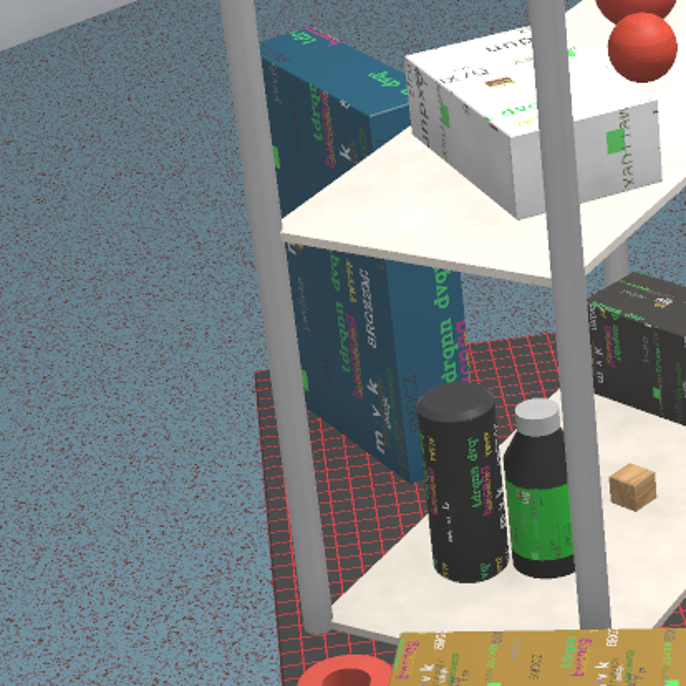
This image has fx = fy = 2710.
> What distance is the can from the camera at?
That's 1.83 meters.
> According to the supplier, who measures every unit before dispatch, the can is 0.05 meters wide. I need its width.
0.05 meters
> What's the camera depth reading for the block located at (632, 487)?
That's 1.86 meters.
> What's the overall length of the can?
0.14 meters end to end.
